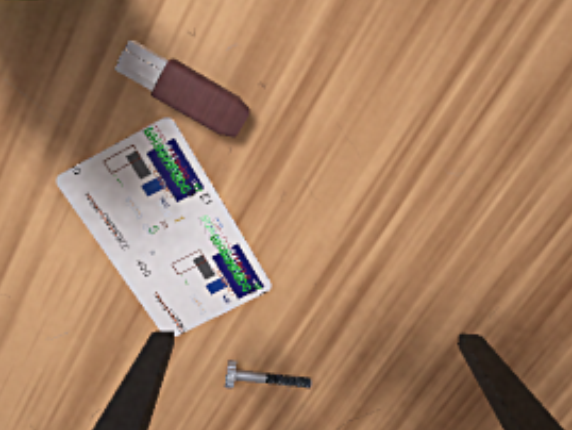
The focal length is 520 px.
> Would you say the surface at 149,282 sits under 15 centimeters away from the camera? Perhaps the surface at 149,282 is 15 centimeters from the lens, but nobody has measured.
no
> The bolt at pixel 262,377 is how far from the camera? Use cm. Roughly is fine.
23 centimeters
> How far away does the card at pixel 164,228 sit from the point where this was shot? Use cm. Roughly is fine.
21 centimeters
